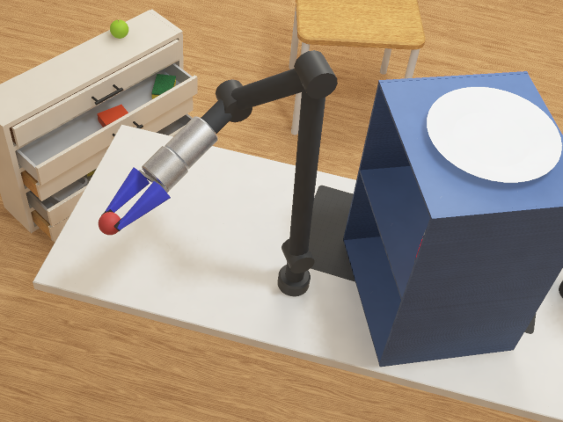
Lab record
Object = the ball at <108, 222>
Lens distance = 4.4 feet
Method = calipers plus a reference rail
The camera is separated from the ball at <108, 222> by 4.4 feet.
